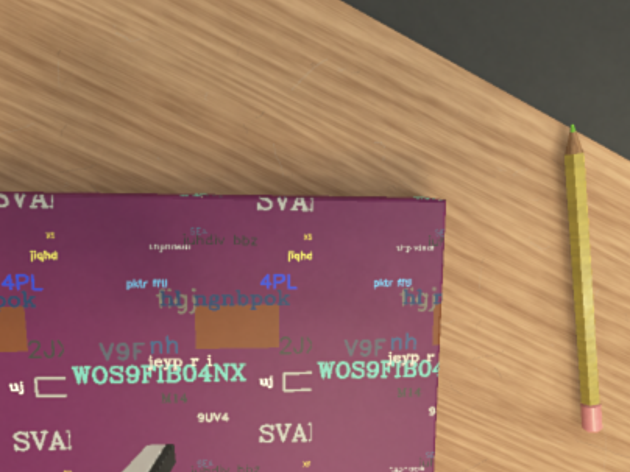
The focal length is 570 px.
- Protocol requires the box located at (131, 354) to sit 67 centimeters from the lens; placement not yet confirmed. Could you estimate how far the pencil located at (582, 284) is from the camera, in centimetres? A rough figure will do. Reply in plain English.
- Depth: 21 centimeters.
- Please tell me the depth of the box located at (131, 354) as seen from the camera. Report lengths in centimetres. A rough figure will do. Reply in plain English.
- The box located at (131, 354) sits about 18 centimeters away.
